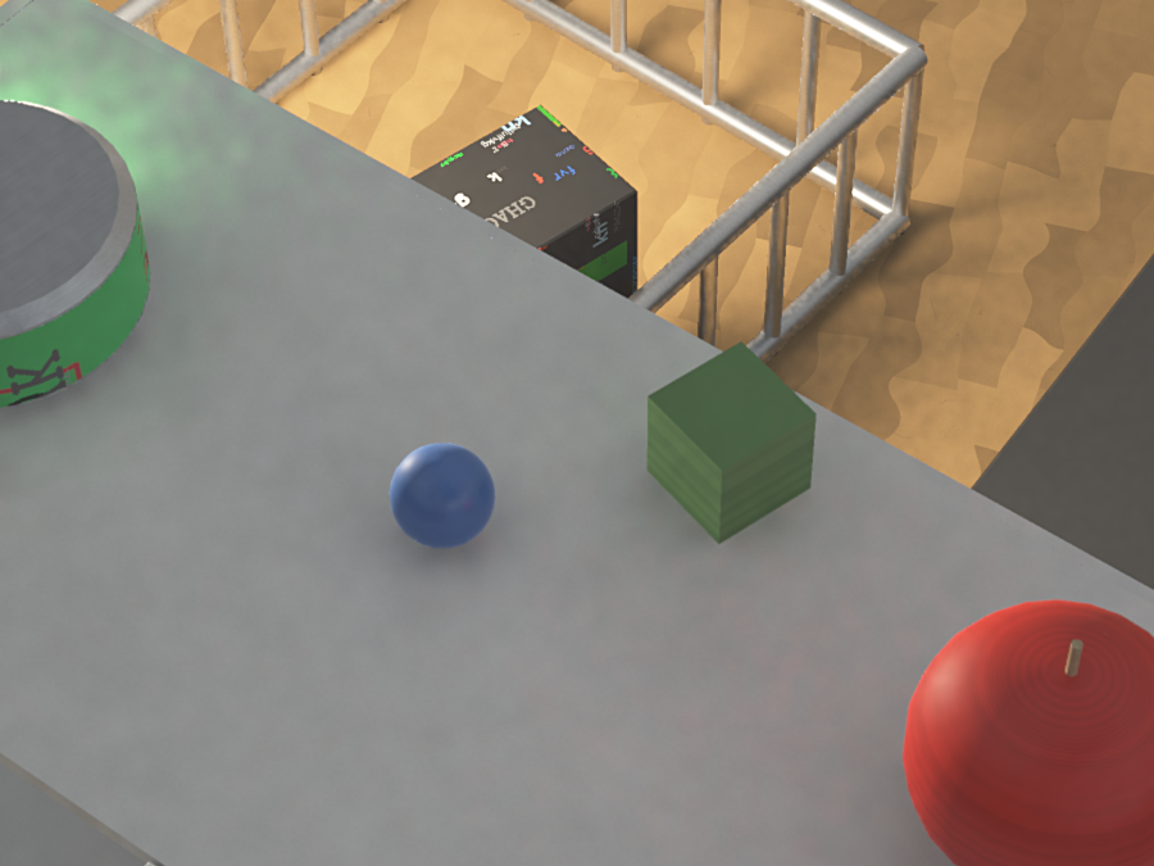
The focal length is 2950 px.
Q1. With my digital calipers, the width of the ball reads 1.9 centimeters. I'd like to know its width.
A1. 1.9 centimeters

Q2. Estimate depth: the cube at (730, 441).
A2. 53.9 centimeters

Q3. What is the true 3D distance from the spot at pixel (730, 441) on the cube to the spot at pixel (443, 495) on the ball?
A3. 5.3 centimeters

